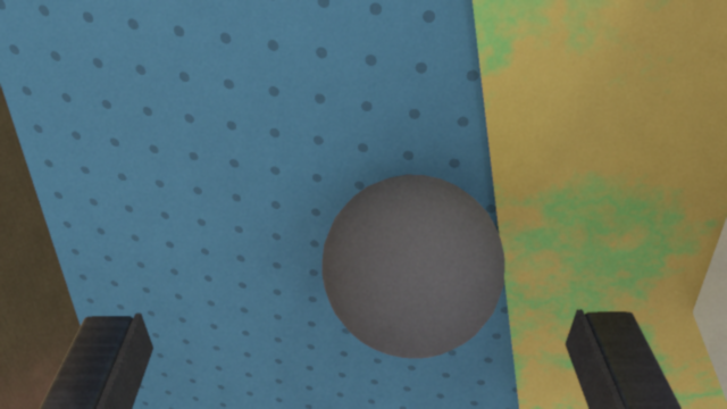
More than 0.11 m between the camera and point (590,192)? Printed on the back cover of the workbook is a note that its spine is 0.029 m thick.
Yes

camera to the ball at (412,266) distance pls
Approximately 0.112 m

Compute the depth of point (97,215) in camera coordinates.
Approximately 0.177 m

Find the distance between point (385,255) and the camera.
Approximately 0.113 m

